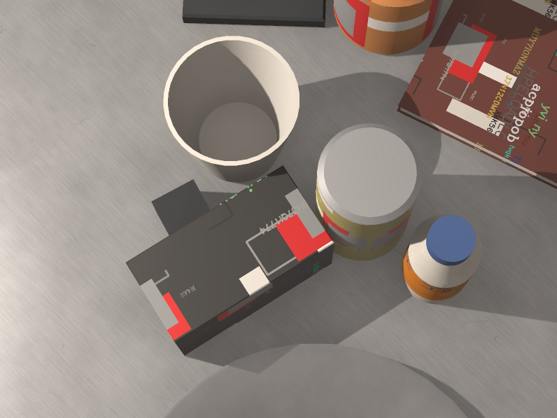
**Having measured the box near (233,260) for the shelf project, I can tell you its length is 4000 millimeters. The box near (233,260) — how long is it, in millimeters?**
Roughly 122 millimeters. The 4000 millimeters figure must have the wrong number or unit.

